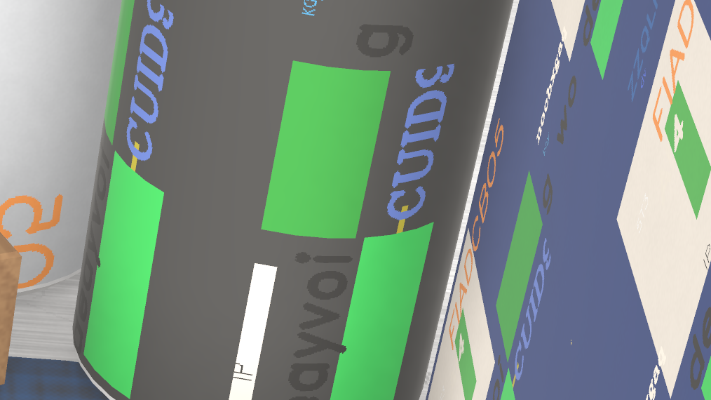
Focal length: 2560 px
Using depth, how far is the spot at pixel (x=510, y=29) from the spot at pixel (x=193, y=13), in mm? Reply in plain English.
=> That's roughly 261 mm.
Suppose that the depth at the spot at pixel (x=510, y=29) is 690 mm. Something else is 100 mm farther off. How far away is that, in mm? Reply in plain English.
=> That would be 790 mm.
